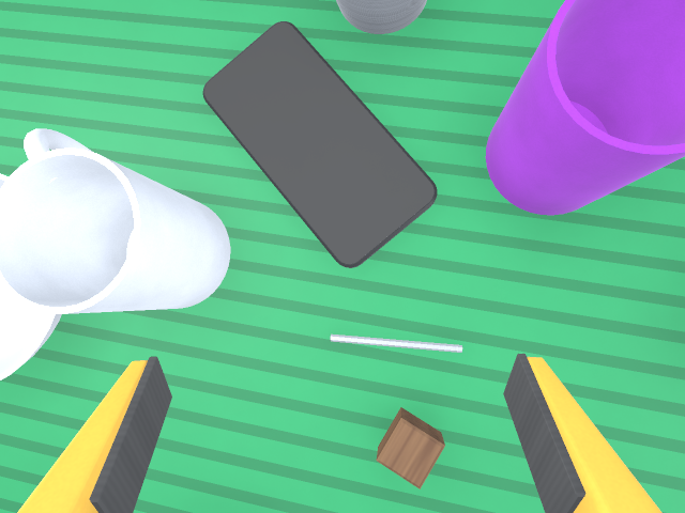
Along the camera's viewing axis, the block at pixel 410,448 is 23 cm out.
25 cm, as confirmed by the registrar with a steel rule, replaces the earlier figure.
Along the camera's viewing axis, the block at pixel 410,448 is 25 cm out.
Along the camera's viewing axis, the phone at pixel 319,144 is 29 cm out.
